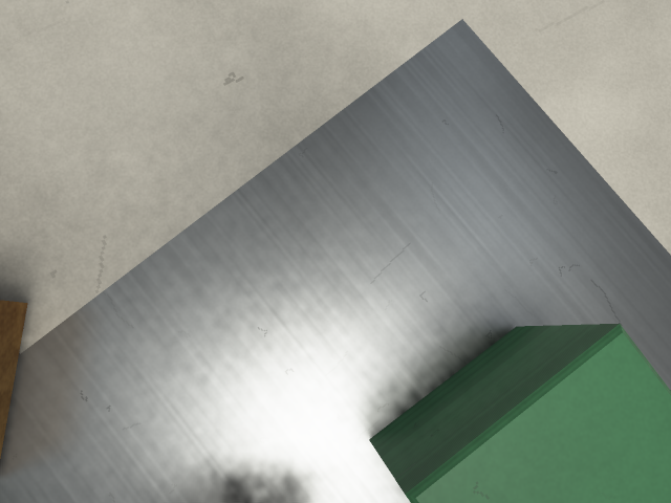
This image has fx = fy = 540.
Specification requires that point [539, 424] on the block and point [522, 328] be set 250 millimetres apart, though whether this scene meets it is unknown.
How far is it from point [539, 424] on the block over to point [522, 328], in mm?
43 millimetres.

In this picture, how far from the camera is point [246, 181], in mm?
131 millimetres.

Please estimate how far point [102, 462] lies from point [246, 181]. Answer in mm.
71 millimetres.

